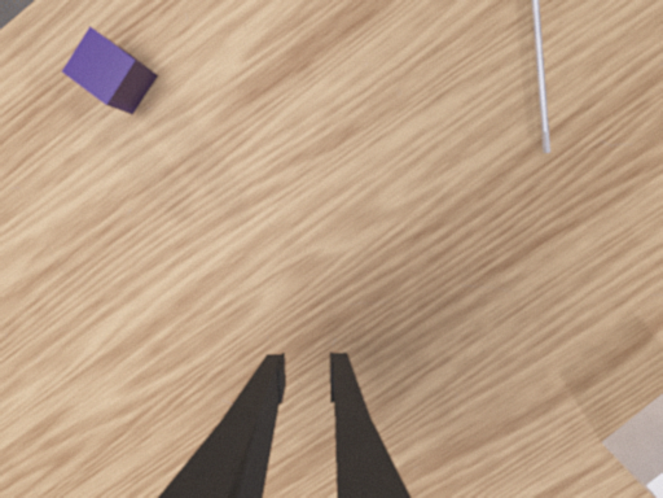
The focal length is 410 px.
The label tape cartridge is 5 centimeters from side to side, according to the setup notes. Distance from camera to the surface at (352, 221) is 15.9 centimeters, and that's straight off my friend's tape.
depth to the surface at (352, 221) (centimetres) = 15.9
